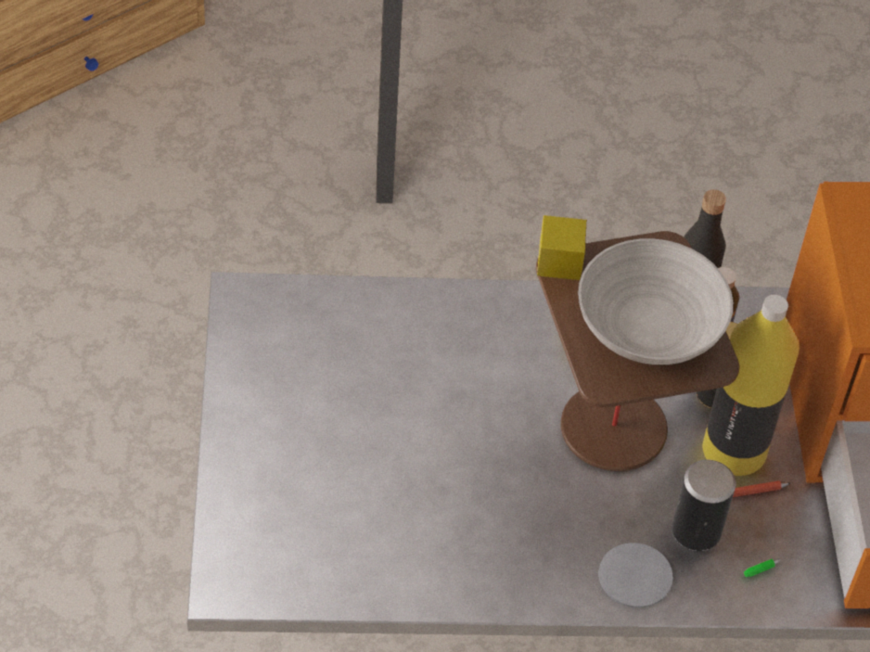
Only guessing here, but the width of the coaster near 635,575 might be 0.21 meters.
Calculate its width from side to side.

The coaster near 635,575 measures 0.09 meters across.

